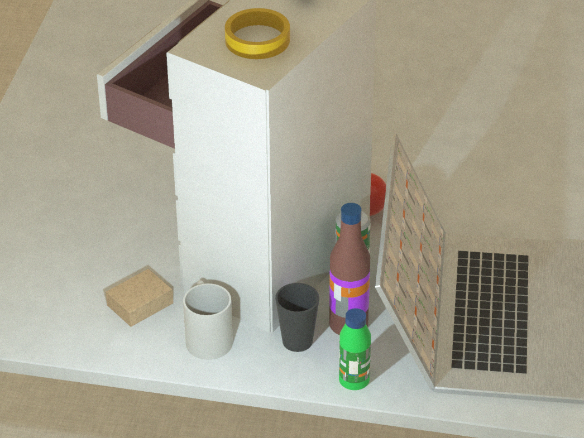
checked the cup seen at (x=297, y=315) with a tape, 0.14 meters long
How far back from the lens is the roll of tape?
3.3 meters.

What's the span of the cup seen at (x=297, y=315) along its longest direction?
0.14 meters.

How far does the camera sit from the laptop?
3.67 meters.

